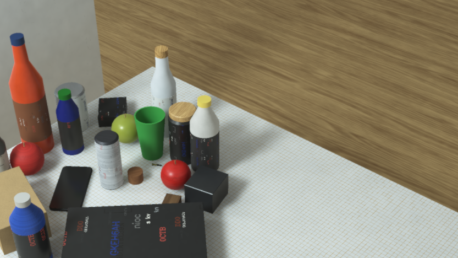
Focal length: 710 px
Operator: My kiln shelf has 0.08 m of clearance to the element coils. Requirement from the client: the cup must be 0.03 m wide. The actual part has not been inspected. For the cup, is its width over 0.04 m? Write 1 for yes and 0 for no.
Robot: 1
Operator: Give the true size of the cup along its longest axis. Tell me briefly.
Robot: Along its longest axis, the cup measures 0.12 m.
